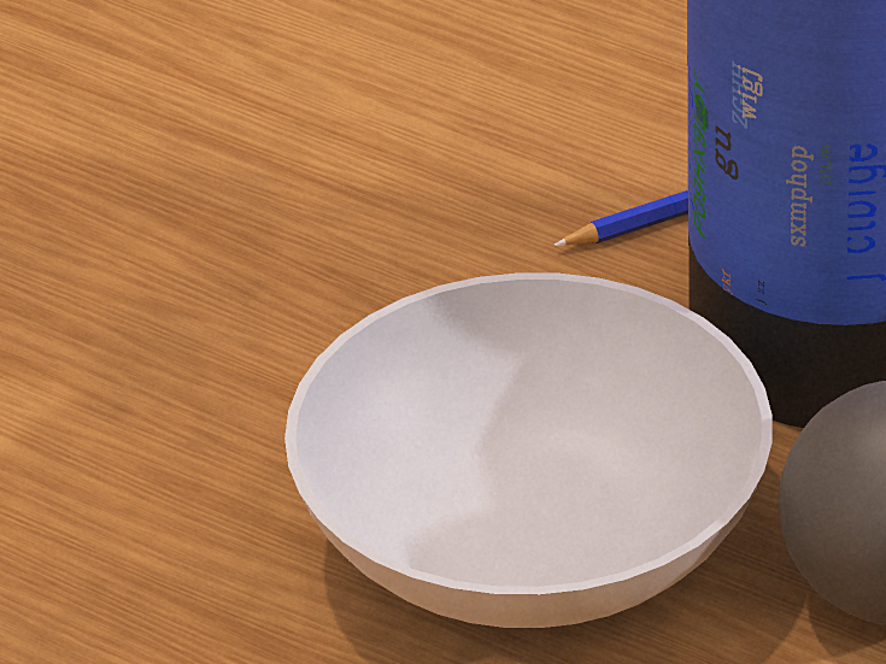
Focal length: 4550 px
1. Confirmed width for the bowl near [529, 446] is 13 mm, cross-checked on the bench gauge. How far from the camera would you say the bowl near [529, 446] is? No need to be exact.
130 centimeters
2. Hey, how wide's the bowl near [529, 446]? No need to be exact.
It looks closer to 13 centimeters, so I'd double-check that 13 mm.
